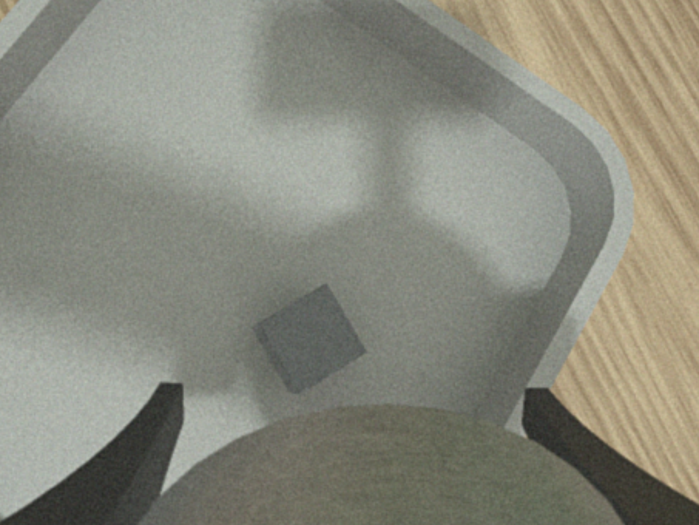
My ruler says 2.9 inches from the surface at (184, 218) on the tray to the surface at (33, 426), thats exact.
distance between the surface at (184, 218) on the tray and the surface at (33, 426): 2.9 inches
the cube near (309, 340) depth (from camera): 7.8 inches
